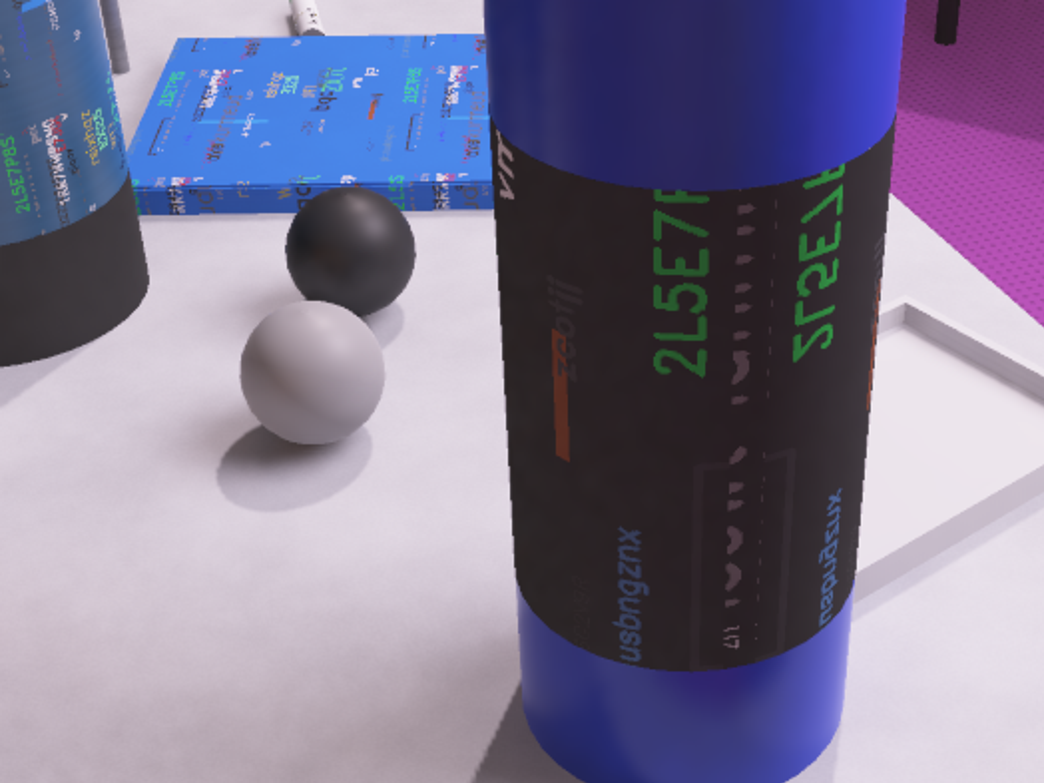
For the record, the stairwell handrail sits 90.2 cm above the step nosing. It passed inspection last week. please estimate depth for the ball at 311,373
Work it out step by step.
True span ≈ 3.8 cm
Edges: (261, 423), (362, 323)
Span in pixels = √((362 - 261)² + (423 - 323)²) = 142 px
Focal length ≈ 1800 px
Distance = focal length × true span / span in pixels = 1800 × 3.8 / 142 = 48.2 cm
